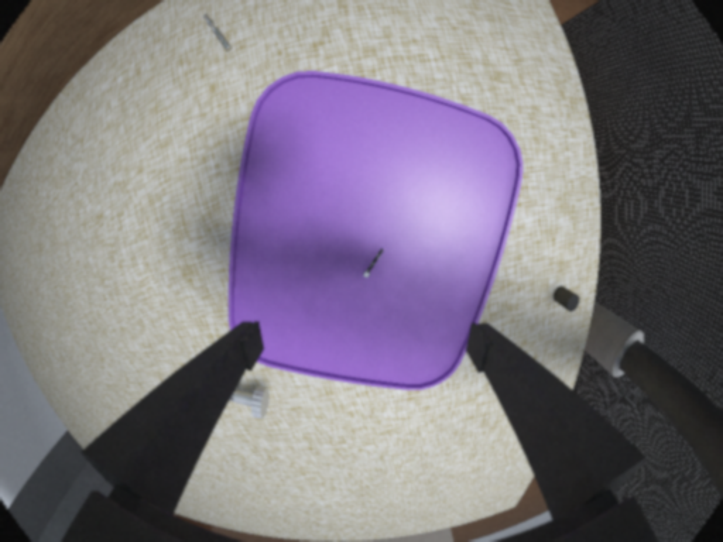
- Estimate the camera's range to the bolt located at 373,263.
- 0.225 m
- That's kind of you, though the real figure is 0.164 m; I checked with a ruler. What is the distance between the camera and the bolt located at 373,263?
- 0.164 m
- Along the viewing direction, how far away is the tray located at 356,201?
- 0.156 m
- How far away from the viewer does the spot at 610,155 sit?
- 0.234 m
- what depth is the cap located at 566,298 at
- 0.162 m
